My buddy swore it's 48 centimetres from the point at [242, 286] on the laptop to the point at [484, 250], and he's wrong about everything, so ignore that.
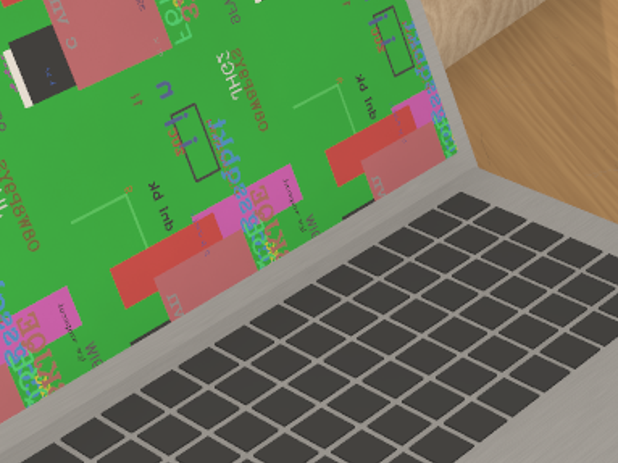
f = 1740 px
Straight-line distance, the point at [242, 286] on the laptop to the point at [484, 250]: 10.3 centimetres.
